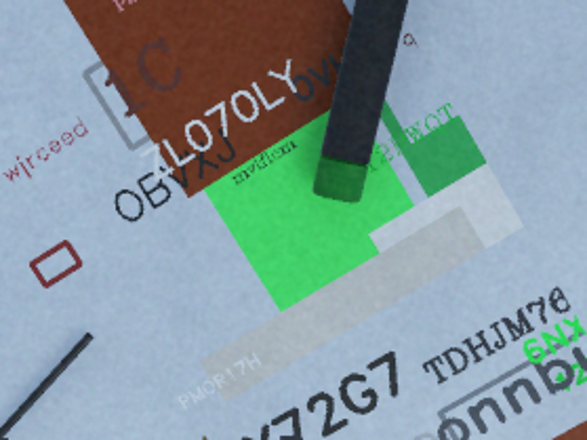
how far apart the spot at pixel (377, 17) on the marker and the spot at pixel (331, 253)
around 8.9 centimetres
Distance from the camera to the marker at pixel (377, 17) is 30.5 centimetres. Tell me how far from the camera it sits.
30.5 centimetres
